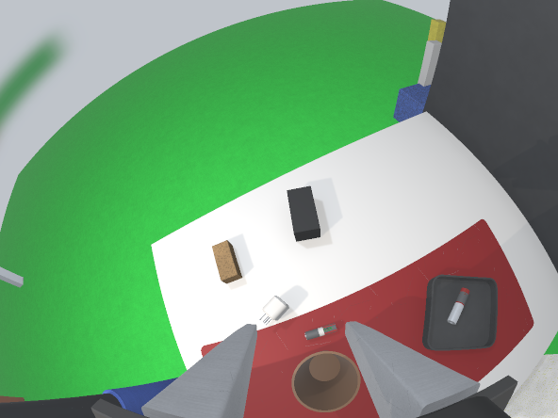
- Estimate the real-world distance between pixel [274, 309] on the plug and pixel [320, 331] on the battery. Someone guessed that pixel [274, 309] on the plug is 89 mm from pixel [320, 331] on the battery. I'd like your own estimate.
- Estimated: 82 mm.
